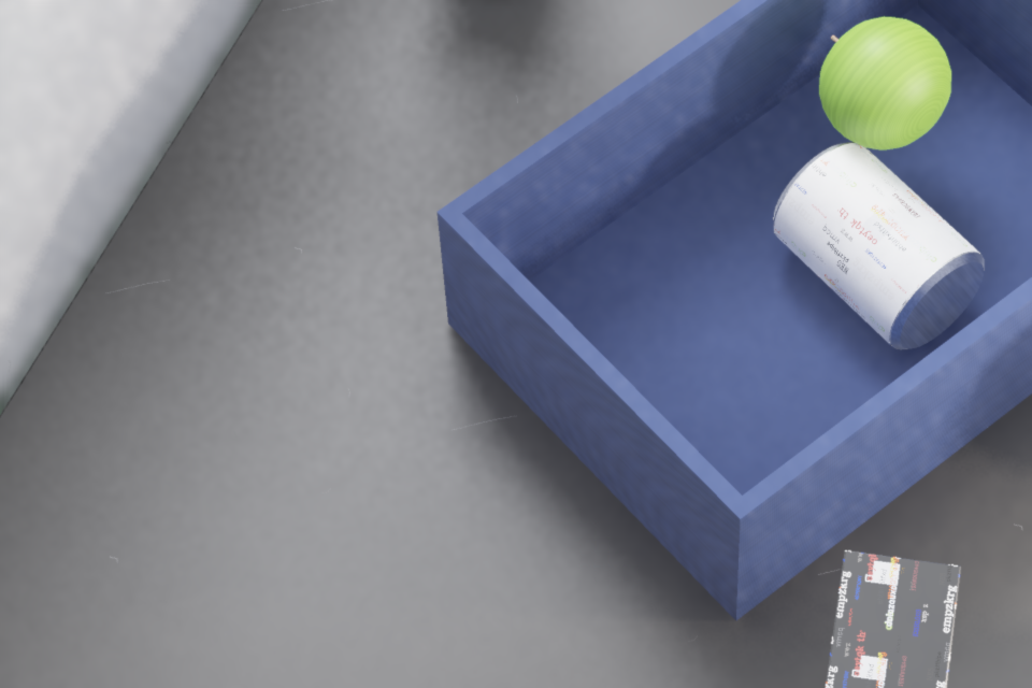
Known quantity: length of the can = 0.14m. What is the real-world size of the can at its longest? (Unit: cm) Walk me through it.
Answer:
Actual span = 14.0 cm (as stated)
There's nothing to calculate: the length is 14.0 cm.
